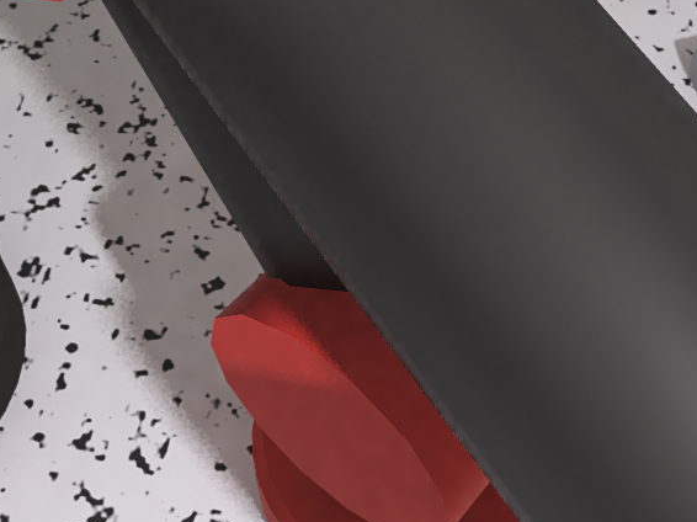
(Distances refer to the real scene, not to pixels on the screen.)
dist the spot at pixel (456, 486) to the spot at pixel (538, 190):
11.9 cm
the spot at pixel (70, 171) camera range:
44.7 cm
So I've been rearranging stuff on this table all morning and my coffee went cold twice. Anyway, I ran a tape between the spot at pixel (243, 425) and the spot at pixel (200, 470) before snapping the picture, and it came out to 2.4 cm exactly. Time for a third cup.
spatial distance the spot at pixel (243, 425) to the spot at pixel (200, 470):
2.4 cm
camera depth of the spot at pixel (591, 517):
13.9 cm
